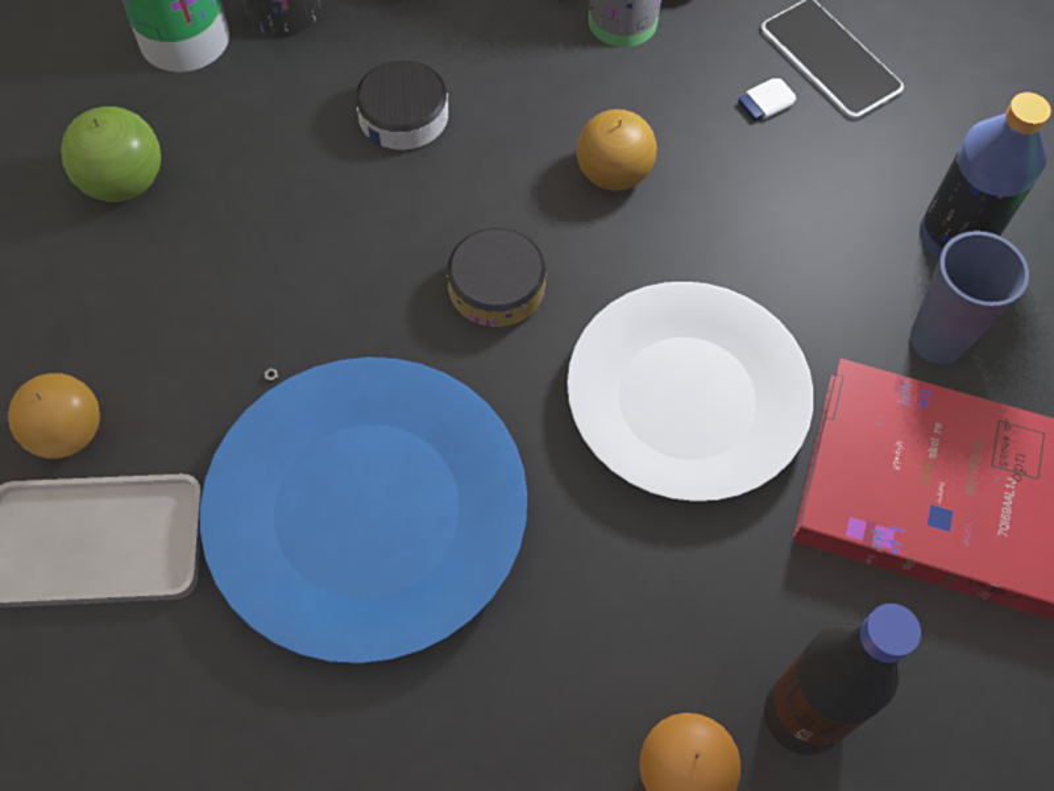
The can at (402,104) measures 83 mm across.
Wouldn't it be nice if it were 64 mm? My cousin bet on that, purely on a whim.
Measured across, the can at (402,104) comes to 83 mm.
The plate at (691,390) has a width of 201 mm.
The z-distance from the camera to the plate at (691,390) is 995 mm.
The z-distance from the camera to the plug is 1128 mm.
